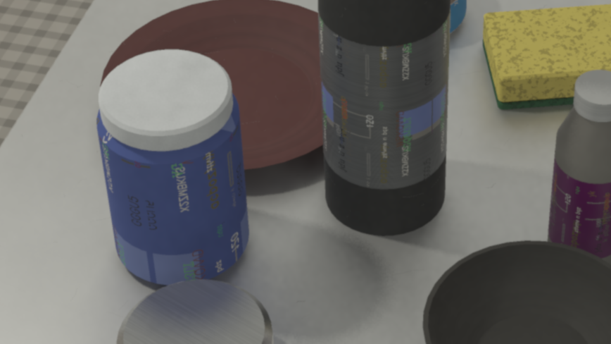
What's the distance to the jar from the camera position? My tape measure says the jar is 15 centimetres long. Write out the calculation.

Real span = 15.0 cm (given)
Edges: (158, 51), (191, 280)
Span in pixels = √((191 - 158)² + (280 - 51)²) = 231 px
Focal length ≈ 1630 px
Distance = focal length × real span / span in pixels = 1630 × 15.0 / 231 = 105.8 cm
